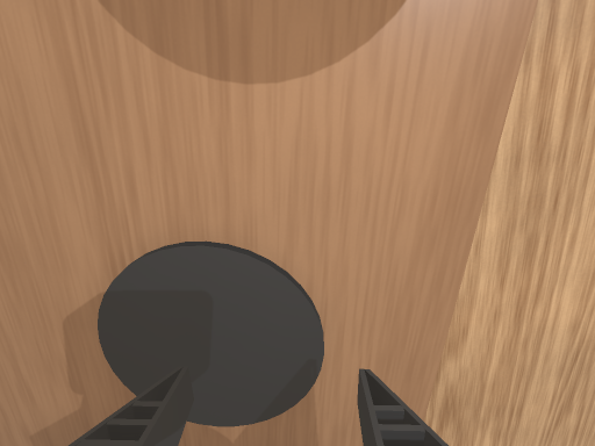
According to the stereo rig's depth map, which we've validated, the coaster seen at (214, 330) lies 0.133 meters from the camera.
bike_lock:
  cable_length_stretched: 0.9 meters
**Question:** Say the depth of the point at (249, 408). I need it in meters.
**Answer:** 0.149 meters.

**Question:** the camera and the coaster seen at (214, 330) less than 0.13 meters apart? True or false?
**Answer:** False.

